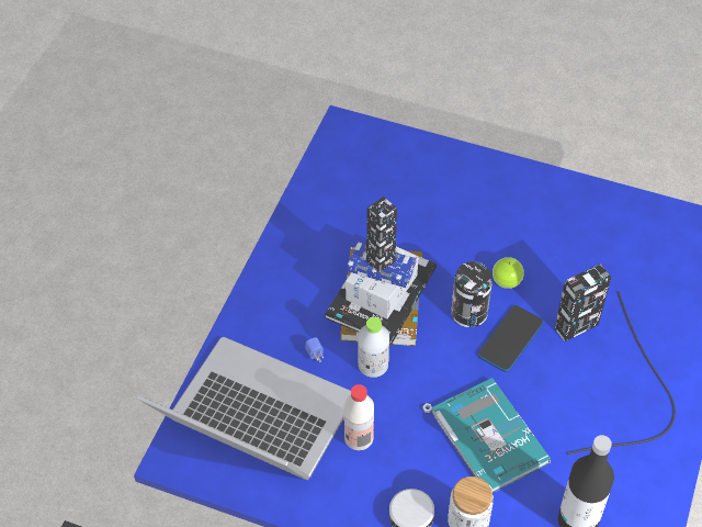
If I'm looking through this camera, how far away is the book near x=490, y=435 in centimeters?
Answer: Approximately 247 cm
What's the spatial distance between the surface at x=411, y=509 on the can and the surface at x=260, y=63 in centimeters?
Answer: Approximately 238 cm
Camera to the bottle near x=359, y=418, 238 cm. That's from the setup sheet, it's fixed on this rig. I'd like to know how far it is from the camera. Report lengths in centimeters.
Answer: 238 cm
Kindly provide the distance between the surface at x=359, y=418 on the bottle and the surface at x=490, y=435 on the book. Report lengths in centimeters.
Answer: Approximately 28 cm
